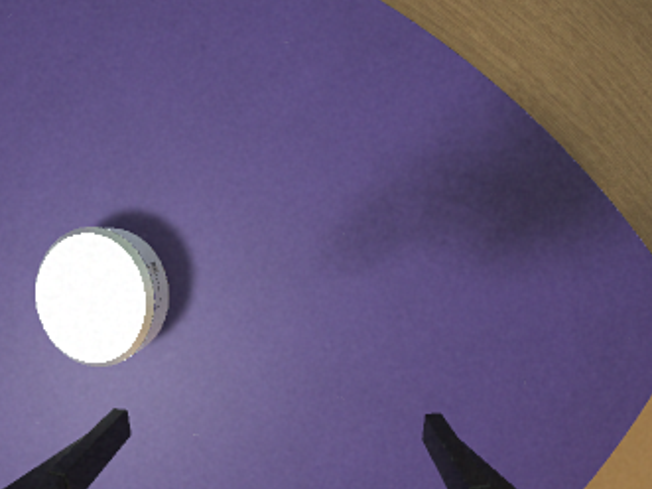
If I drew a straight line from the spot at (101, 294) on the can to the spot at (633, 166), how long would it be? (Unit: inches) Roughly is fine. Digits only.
66

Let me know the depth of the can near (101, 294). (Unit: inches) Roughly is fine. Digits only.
8

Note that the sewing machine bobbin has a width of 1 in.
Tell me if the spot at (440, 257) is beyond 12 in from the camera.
no

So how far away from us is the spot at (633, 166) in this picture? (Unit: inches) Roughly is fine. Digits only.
49

